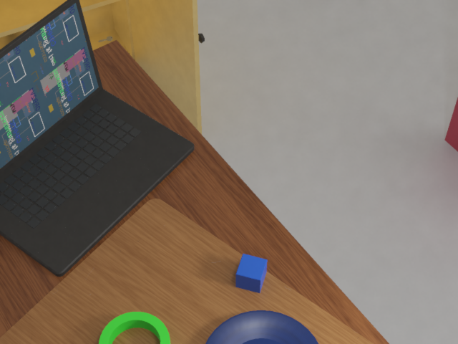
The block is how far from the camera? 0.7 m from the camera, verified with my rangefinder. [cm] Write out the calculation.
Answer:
Depth = 70.0 cm (your figure)
So the depth is 70.0 cm.
